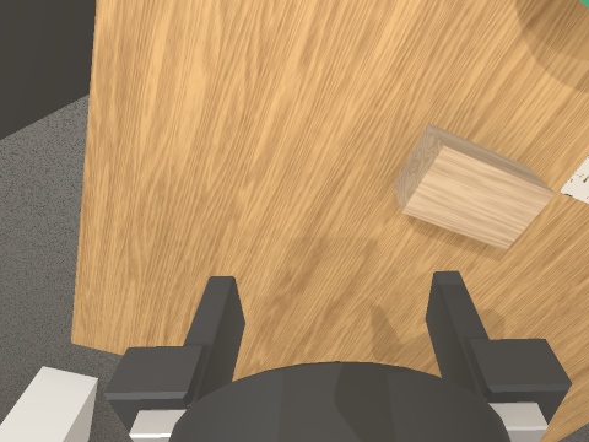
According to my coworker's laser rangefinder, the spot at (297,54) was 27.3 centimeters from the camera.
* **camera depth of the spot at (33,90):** 79.7 centimeters
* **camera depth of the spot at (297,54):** 27.3 centimeters
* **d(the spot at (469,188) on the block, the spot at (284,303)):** 24.5 centimeters
